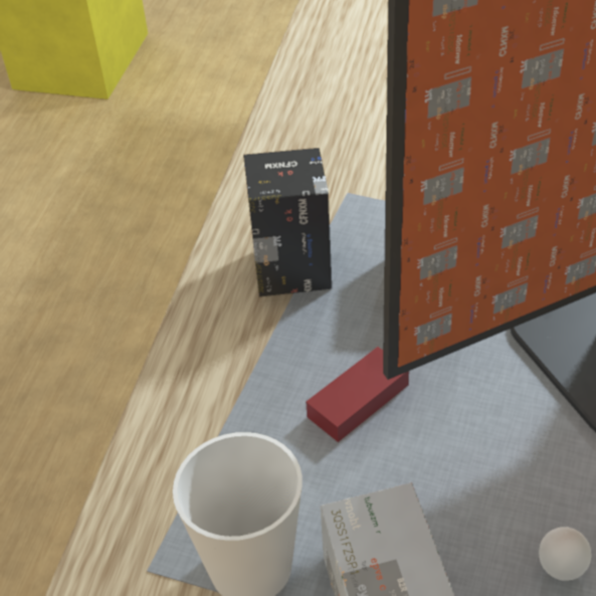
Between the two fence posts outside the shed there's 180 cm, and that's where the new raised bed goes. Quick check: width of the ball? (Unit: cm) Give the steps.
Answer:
Depth ≈ 76.8 cm
Opposite edges: (546, 535), (583, 572)
Span in pixels = sqrt((583 - 546)^2 + (572 - 535)^2) = 52 px
Focal length ≈ 1010 px
Physical span = depth * span in pixels / focal length = 76.8 * 52 / 1010 = 4.0 cm
